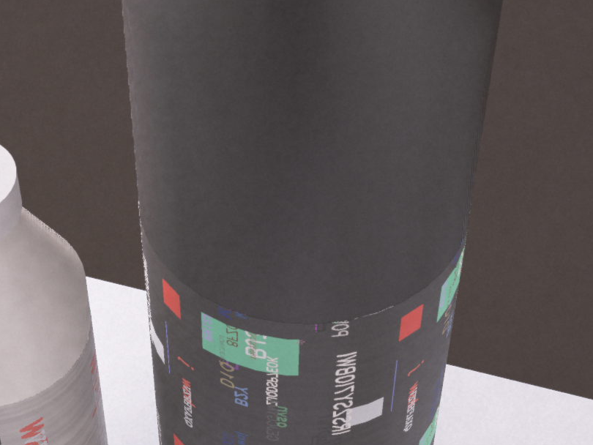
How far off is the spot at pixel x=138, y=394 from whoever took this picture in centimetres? Around 54.8 centimetres.
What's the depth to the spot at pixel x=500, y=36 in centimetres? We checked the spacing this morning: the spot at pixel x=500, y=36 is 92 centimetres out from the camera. From what you told me, 92 centimetres.
